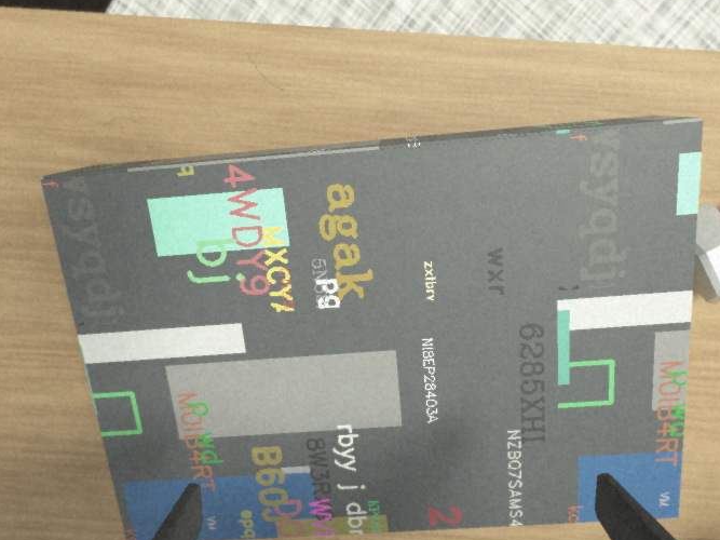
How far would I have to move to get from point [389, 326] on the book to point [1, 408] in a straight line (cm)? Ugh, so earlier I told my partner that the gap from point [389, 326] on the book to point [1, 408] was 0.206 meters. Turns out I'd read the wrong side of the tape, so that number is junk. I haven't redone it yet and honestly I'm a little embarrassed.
They're about 17.8 centimeters apart.

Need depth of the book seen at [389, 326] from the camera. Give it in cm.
The depth is 20.2 centimeters.

